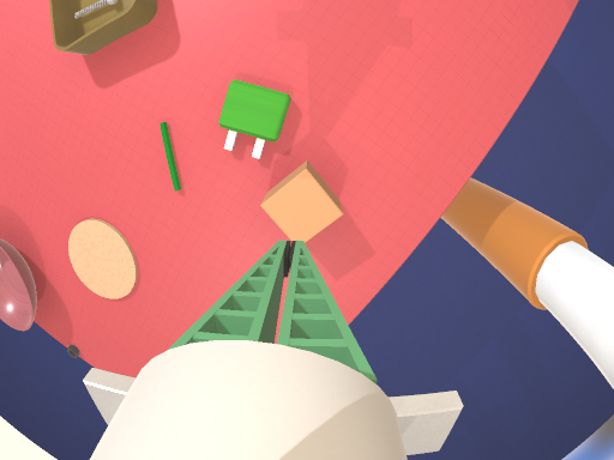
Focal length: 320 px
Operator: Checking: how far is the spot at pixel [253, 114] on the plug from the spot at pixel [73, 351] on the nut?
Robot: Roughly 372 mm in a straight line.
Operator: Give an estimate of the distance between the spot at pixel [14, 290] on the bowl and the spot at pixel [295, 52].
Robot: roughly 443 mm
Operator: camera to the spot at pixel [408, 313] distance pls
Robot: The camera is 1326 mm from the spot at pixel [408, 313].
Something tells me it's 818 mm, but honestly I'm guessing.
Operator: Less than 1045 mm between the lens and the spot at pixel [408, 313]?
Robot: no
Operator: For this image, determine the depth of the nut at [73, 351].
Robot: I'd estimate 312 mm.
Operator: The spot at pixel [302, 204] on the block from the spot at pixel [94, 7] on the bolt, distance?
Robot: Somewhere around 249 mm.
